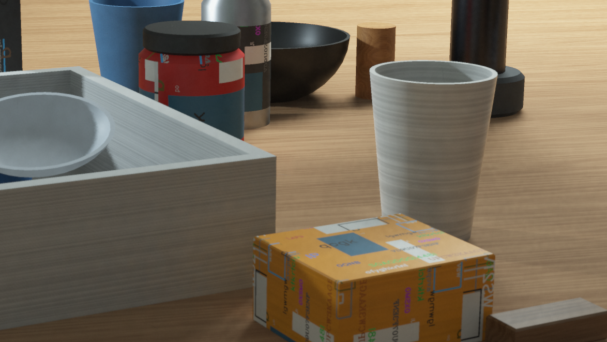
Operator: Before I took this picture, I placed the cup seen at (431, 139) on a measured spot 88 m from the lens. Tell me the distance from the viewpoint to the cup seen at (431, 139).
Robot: About 87.9 centimeters, going by the photo. Is 88 m a typo?
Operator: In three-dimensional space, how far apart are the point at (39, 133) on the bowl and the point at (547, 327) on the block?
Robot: 34.2 centimeters
